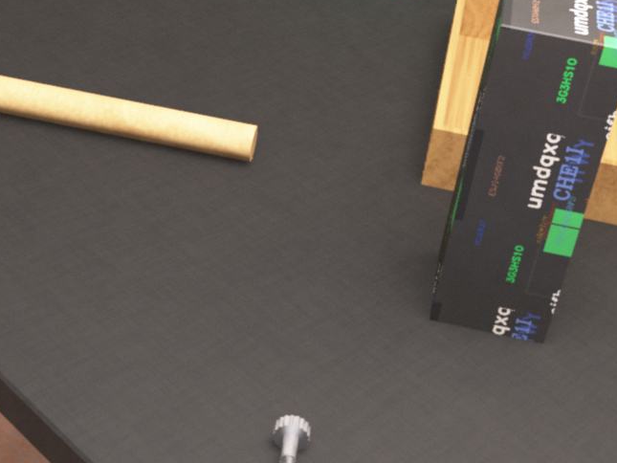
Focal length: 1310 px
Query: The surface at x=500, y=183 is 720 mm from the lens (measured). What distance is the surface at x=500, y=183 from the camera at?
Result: 720 mm
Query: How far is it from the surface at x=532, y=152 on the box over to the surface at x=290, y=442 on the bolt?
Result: 202 mm
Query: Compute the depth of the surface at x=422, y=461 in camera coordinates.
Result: 691 mm
